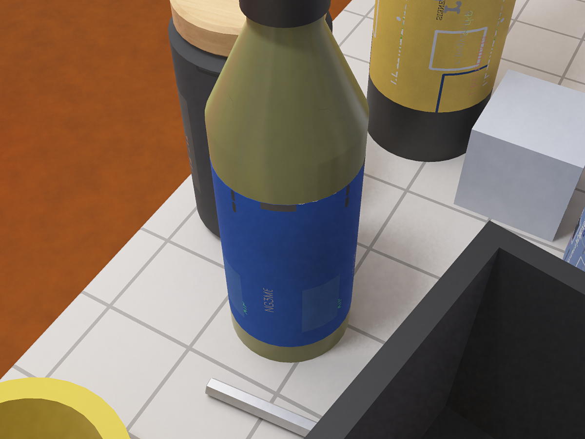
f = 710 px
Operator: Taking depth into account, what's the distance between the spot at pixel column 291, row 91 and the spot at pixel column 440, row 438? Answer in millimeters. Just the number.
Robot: 176
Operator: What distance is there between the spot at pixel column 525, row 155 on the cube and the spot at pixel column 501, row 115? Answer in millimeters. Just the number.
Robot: 27
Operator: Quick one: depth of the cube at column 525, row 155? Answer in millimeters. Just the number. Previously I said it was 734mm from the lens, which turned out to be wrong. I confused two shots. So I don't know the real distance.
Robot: 365
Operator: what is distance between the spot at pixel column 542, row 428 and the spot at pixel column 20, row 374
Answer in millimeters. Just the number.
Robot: 241
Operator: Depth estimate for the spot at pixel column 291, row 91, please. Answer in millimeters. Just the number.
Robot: 235
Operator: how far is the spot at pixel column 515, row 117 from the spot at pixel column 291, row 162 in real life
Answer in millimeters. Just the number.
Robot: 181
